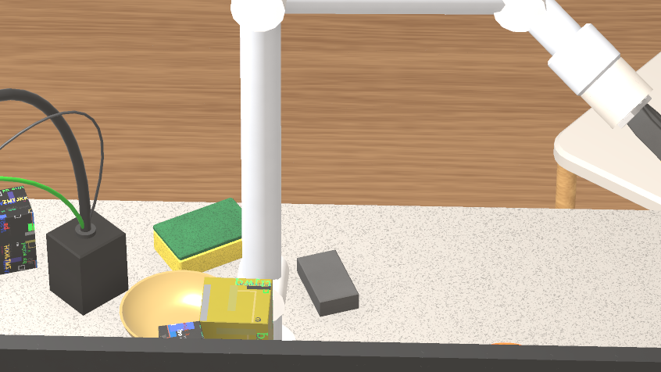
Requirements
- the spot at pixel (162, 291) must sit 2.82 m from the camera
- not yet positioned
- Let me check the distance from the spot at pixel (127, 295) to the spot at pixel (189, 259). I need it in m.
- 0.1 m
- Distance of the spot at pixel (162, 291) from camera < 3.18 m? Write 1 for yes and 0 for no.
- 0
